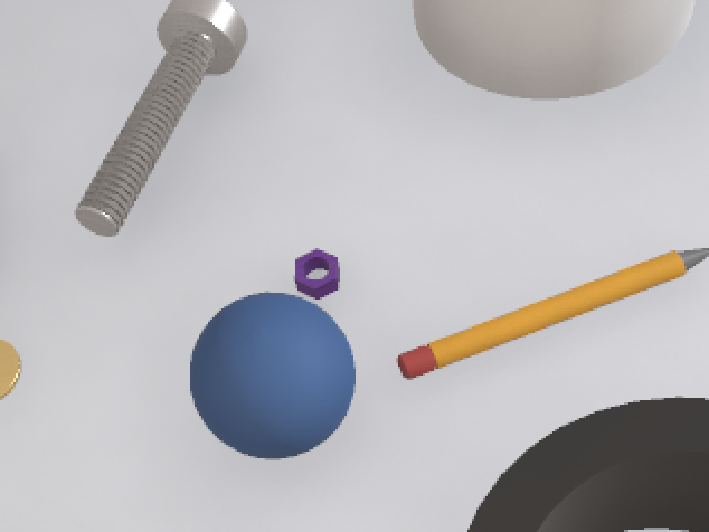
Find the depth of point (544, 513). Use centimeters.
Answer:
about 22.8 centimetres
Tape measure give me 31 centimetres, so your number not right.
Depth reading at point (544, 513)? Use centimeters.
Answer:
31 centimetres
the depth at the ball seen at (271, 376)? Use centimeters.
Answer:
about 35.2 centimetres
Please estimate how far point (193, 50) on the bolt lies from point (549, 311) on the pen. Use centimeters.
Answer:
about 20.5 centimetres
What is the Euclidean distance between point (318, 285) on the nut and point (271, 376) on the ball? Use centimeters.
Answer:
about 8.3 centimetres
